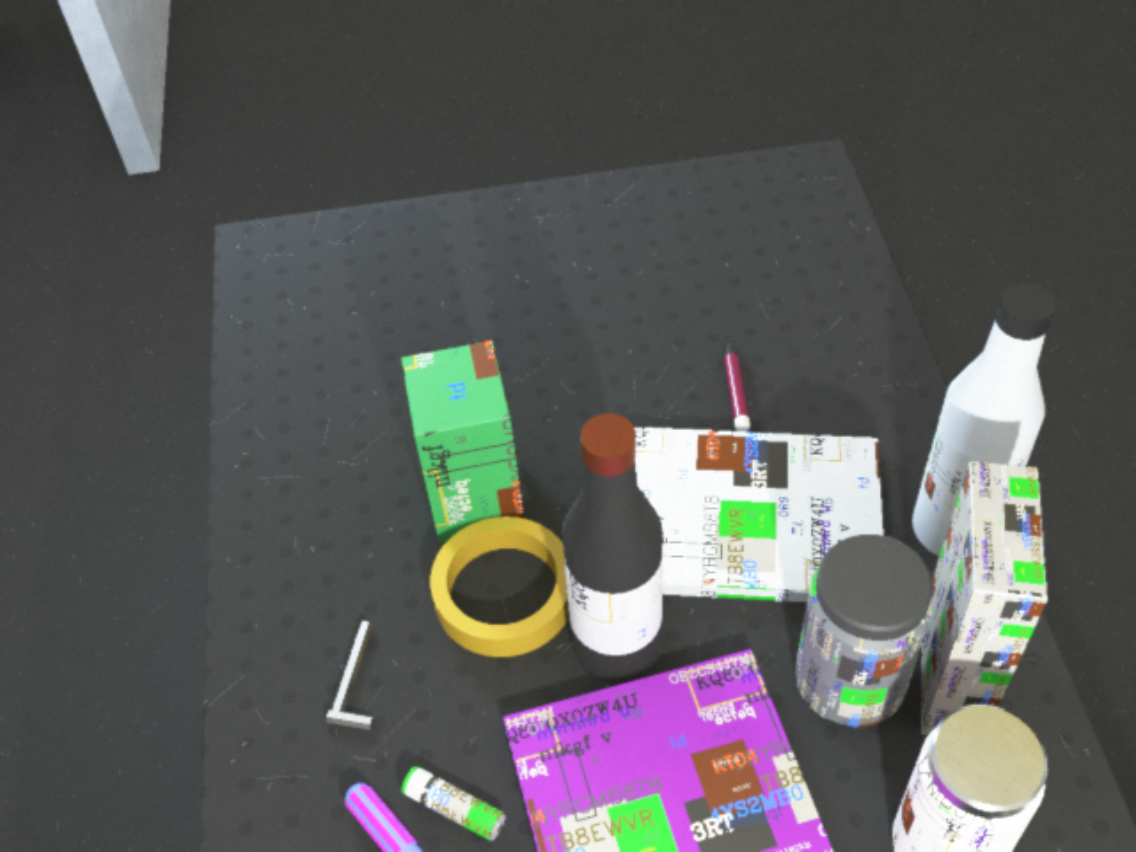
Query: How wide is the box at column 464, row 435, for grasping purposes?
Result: Maybe 6.1 cm.
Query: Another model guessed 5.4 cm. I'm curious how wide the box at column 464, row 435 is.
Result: Something like 6.1 cm.
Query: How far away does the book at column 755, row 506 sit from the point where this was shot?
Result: Its depth is about 94.2 cm.
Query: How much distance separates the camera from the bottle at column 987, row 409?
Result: The bottle at column 987, row 409 sits about 80.6 cm away.
